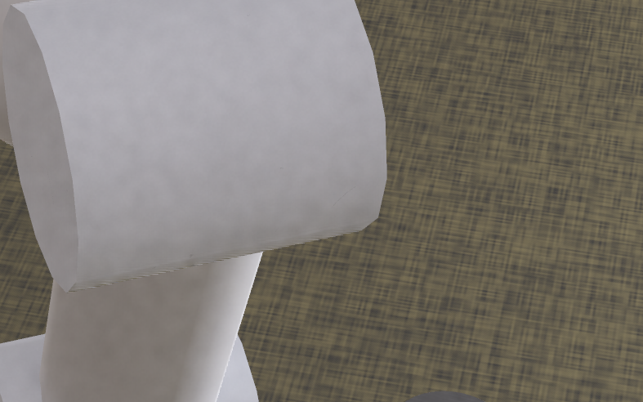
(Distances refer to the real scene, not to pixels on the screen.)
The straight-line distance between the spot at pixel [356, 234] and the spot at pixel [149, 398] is 536 mm.
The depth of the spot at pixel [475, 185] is 1474 mm.
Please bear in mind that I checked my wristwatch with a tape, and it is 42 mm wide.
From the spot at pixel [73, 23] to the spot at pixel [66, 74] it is 23 mm.
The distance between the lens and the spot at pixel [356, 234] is 1433 mm.
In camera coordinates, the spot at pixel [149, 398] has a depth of 908 mm.
